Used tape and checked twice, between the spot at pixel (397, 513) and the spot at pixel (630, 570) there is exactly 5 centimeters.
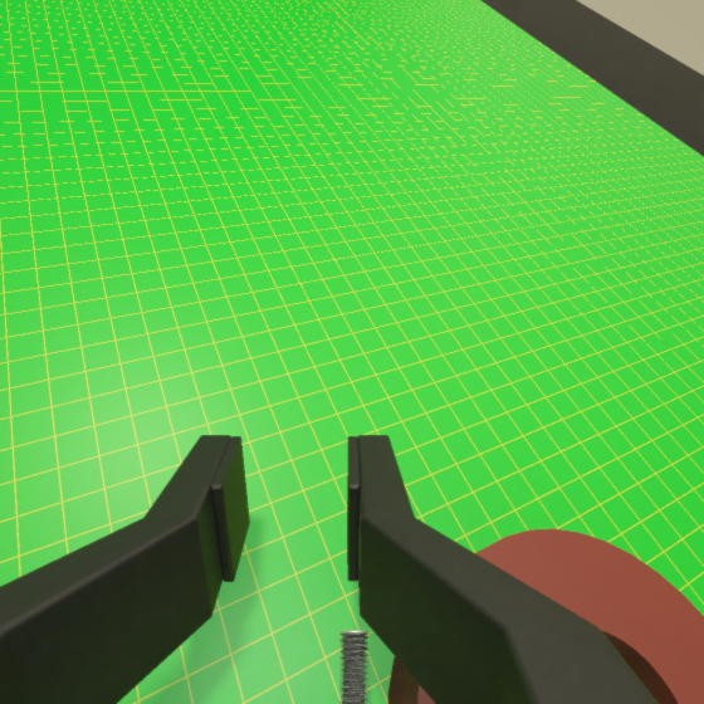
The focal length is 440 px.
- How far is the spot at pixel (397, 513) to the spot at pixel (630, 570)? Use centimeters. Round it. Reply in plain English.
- Measured in 3D, the distance from the spot at pixel (397, 513) to the spot at pixel (630, 570) is 5 centimeters.
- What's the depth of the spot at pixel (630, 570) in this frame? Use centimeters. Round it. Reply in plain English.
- The spot at pixel (630, 570) sits 8 centimeters from the camera.
